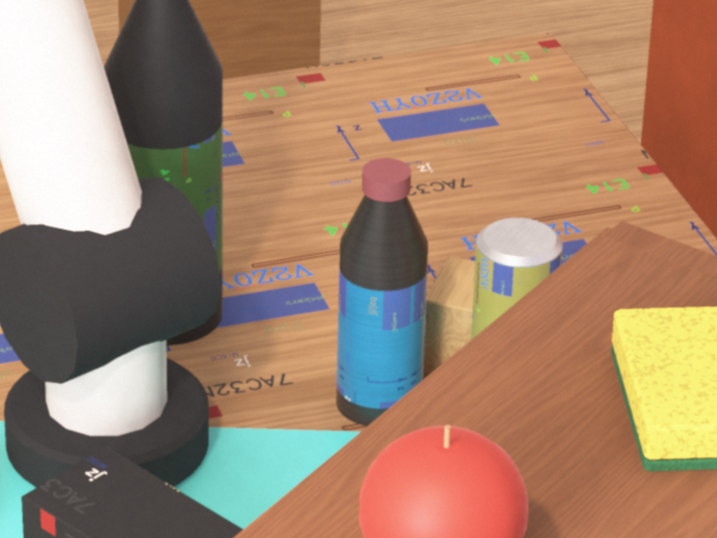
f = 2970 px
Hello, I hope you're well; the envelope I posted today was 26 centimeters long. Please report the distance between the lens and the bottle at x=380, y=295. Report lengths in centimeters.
183 centimeters
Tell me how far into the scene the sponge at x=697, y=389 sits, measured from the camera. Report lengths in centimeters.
136 centimeters
